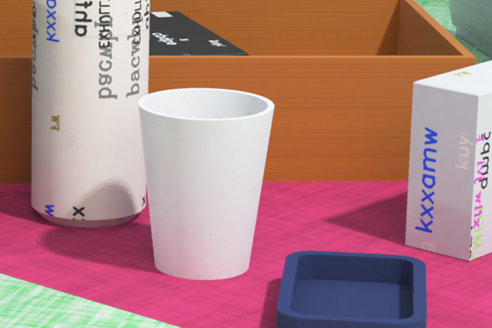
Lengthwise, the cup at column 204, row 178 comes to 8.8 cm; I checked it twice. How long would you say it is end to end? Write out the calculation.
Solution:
Physical span ≈ 8.8 cm (from the question)
Answer: 8.8 cm
